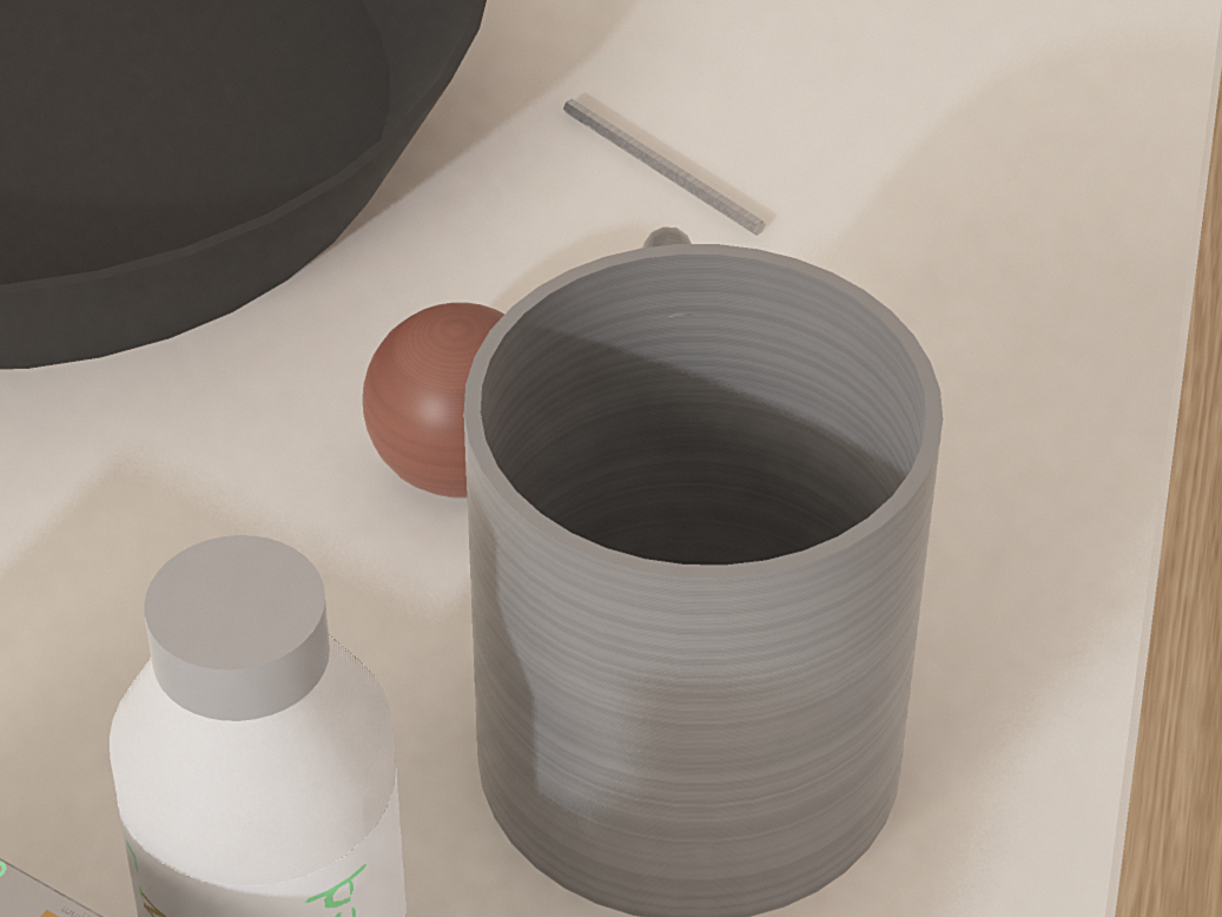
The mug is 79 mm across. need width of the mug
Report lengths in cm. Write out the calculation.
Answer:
True size ≈ 7.9 cm, as given
Answer: 7.9 cm
